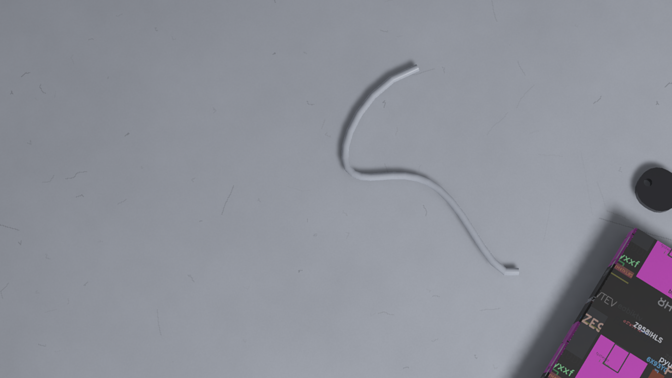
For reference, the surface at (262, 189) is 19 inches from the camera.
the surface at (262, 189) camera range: 19 inches.
